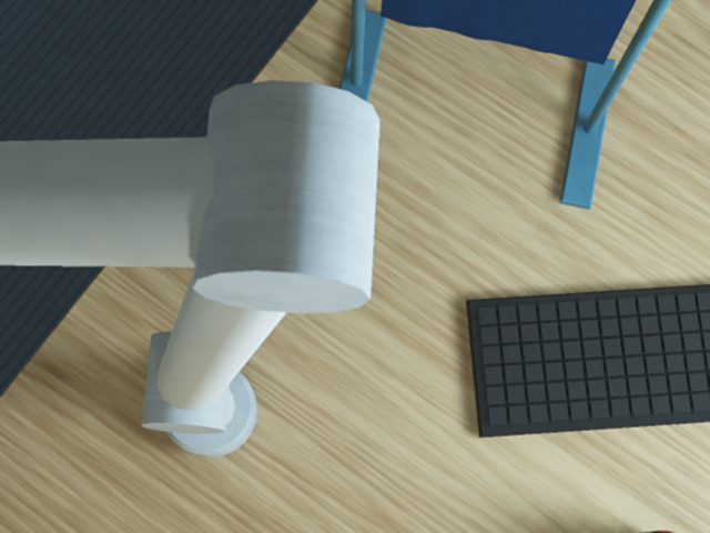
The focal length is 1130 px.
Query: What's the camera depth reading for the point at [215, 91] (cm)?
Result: 179.5 cm
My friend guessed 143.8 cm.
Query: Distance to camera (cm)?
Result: 179.5 cm
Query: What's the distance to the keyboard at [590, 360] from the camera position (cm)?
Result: 105.3 cm
